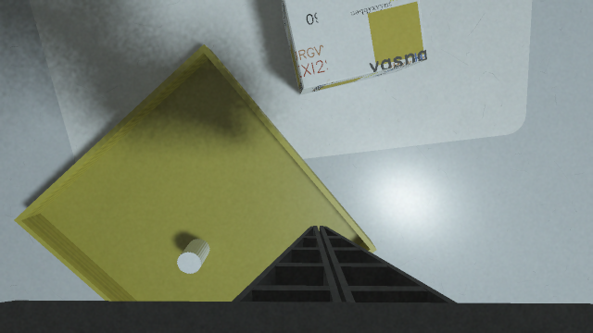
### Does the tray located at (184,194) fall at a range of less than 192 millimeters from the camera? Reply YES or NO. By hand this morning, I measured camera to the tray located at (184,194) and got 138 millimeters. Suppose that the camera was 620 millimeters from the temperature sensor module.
YES

